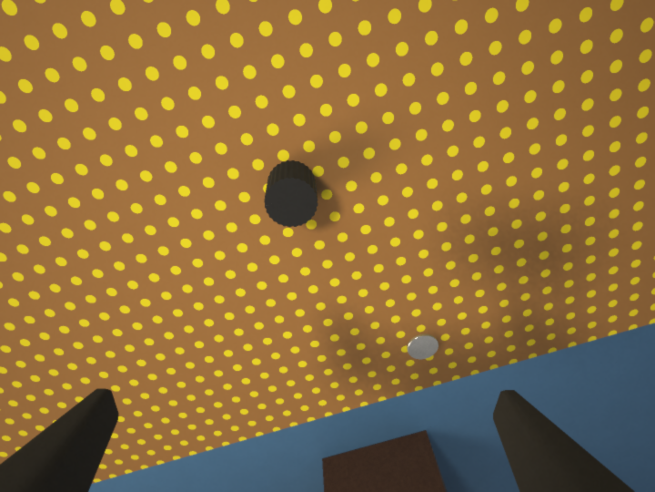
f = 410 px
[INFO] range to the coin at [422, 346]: 27cm.
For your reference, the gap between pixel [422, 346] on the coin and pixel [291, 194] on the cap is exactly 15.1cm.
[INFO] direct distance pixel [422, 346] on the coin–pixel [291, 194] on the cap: 15.1cm.
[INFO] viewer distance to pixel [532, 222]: 24.3cm.
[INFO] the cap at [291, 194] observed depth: 19.6cm.
